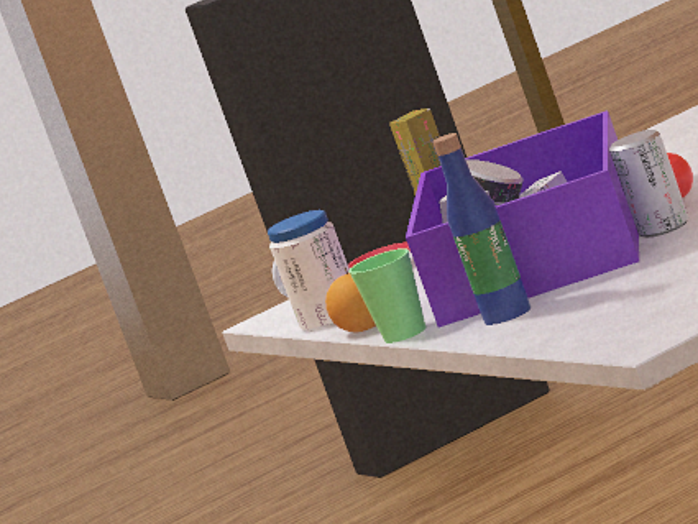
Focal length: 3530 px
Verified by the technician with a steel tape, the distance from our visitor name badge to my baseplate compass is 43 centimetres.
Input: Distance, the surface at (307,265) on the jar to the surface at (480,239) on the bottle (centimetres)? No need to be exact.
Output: Just about 37 centimetres.
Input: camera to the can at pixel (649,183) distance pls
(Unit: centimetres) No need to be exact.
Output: The can at pixel (649,183) sits about 438 centimetres away.
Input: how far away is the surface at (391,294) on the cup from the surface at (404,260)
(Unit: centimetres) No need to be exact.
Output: I get 5 centimetres.
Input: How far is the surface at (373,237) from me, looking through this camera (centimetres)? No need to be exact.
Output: 620 centimetres from the camera.
